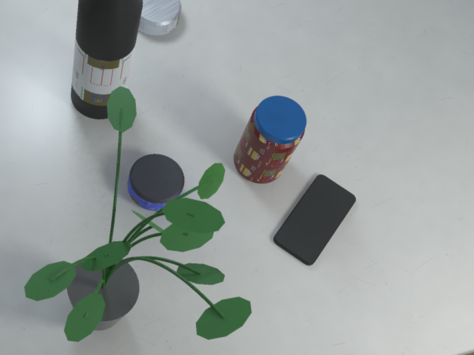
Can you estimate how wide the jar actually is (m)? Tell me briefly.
It measures about 0.079 metres.
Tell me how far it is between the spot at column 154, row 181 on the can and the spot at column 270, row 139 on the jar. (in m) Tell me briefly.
About 0.183 metres apart.
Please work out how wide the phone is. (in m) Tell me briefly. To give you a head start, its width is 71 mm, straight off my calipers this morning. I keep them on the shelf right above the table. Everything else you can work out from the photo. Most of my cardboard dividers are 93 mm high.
From what you told me, 0.071 metres.
